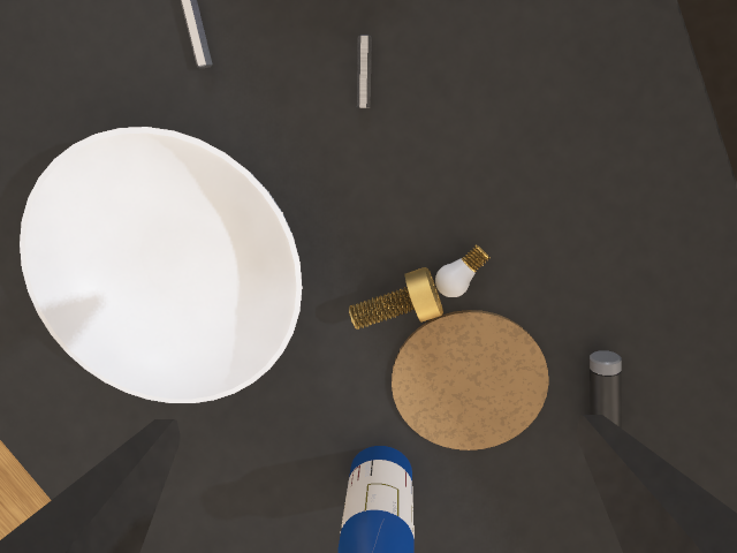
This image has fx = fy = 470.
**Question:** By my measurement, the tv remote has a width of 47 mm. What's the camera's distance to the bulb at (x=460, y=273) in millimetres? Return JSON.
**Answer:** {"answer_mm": 275}

